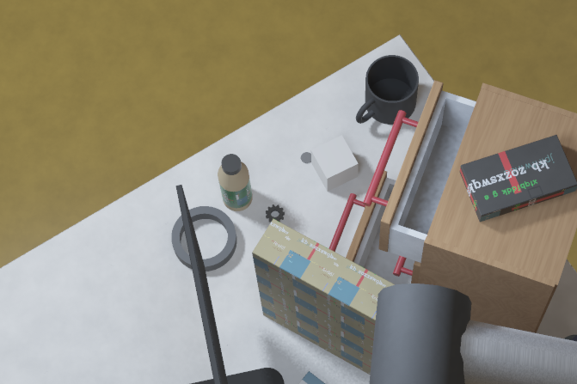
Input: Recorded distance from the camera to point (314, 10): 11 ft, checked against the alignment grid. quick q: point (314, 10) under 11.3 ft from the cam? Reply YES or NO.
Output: YES.
